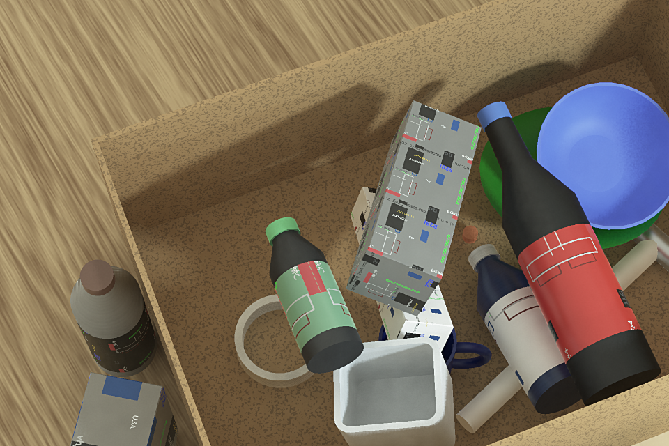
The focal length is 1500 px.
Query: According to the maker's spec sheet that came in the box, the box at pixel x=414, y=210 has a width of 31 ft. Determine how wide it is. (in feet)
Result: Roughly 0.3 ft. The 31 ft figure must have the wrong number or unit.
